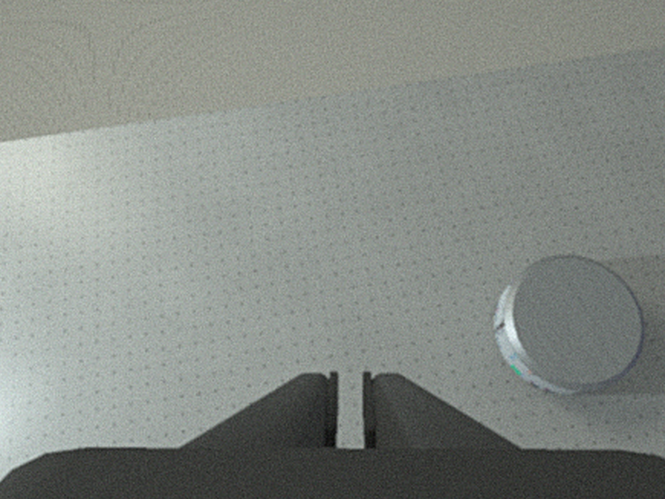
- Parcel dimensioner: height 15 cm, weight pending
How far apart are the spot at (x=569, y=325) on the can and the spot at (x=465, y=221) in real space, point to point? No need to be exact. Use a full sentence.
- Between the spot at (x=569, y=325) on the can and the spot at (x=465, y=221), the distance is 10 cm.
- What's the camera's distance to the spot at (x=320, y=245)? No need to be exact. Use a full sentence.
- The camera is separated from the spot at (x=320, y=245) by 39 cm.
